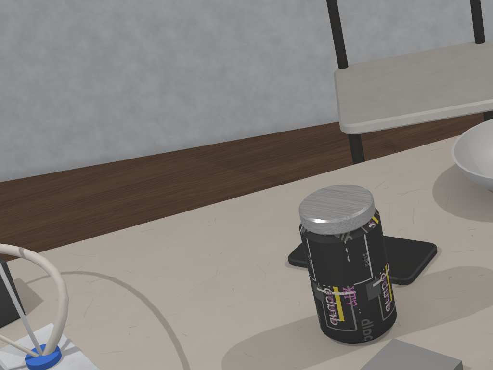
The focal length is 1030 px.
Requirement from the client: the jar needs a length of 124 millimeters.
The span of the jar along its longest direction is 140 millimeters.
